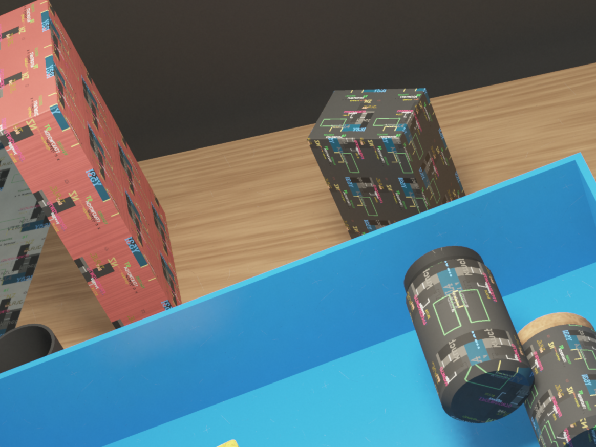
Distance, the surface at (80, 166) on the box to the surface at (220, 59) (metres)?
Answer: 0.385 m
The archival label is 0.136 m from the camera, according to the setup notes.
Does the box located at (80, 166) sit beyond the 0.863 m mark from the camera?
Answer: Yes
